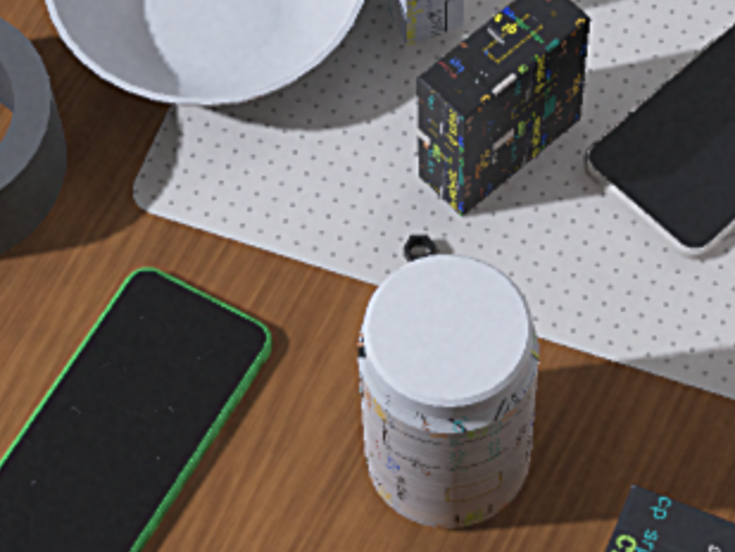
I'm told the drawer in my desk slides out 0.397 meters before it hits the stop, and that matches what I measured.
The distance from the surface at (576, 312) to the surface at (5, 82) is 0.269 meters.
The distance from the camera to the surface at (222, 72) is 1.085 meters.
